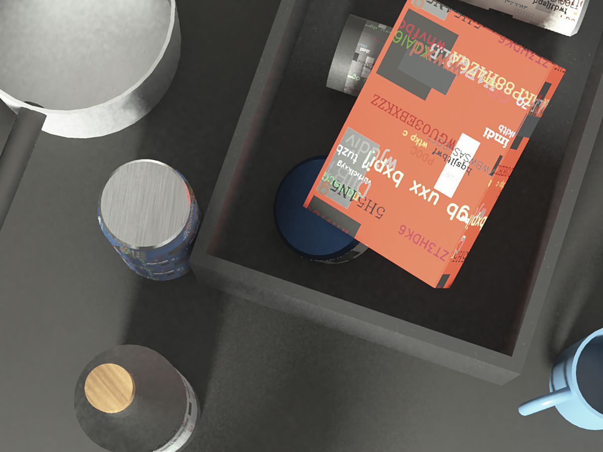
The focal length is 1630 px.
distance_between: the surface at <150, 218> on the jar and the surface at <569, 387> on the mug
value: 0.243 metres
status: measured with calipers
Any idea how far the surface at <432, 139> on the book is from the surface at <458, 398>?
0.164 metres.
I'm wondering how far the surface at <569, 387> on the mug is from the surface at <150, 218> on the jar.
0.243 metres.
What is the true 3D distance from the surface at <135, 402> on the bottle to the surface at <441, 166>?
0.222 metres.
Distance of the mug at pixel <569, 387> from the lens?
0.877 metres.
